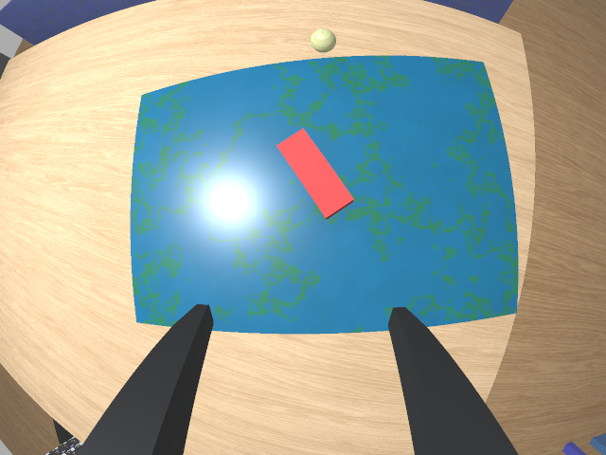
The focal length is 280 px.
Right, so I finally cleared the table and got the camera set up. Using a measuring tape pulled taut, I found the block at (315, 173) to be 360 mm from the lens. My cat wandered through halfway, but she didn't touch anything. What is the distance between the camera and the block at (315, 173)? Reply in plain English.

The z-distance from the camera to the block at (315, 173) is 360 mm.

